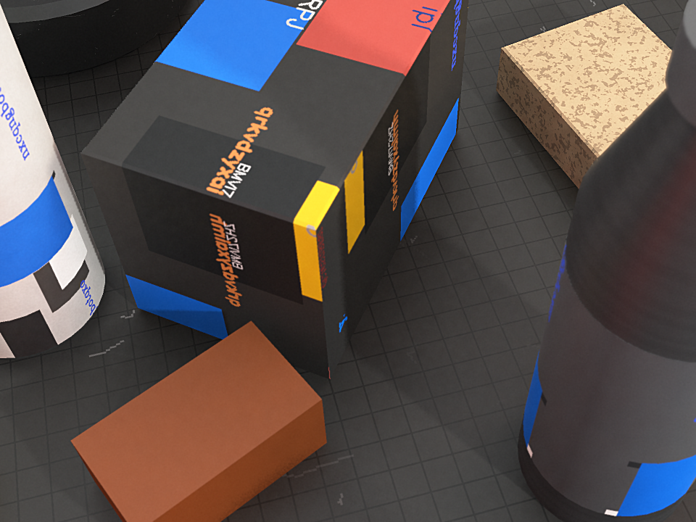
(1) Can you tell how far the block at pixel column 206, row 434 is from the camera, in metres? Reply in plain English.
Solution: Around 0.261 m.
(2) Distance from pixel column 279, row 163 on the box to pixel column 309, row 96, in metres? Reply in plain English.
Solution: About 0.026 m apart.
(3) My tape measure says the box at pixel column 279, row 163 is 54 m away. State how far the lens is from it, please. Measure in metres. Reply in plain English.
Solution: About 0.253 m, going by the photo. Is 54 m a typo?
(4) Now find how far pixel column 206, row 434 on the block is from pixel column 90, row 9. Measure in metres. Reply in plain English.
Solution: That's roughly 0.187 m.
